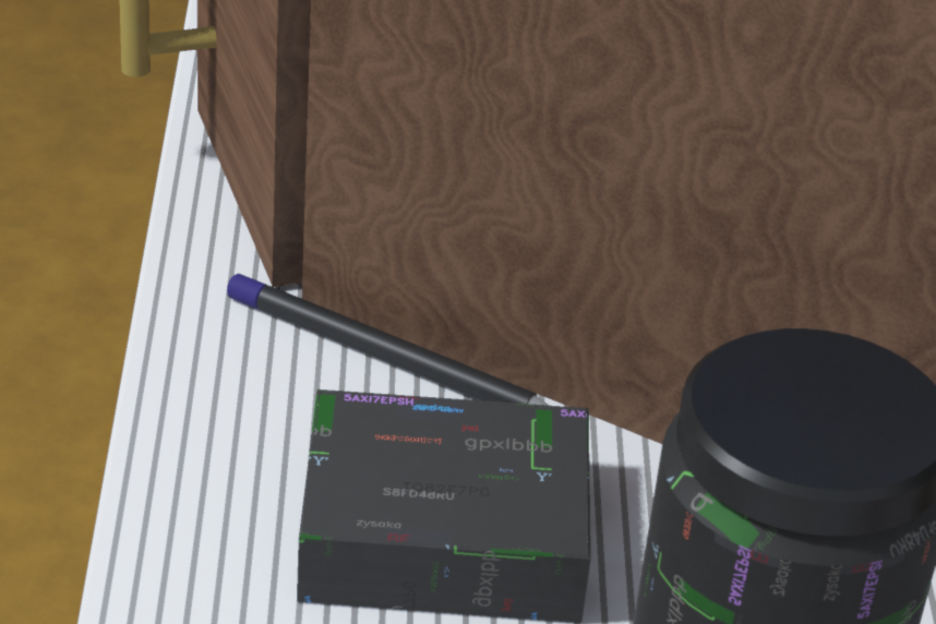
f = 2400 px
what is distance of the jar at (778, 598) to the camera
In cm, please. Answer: 59.1 centimetres
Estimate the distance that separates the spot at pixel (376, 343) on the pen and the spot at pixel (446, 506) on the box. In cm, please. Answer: 11.1 centimetres
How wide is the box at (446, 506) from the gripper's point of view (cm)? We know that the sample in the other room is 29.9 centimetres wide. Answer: 8.7 centimetres
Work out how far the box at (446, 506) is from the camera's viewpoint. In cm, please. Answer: 73.6 centimetres
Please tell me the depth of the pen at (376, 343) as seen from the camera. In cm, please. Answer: 83.1 centimetres
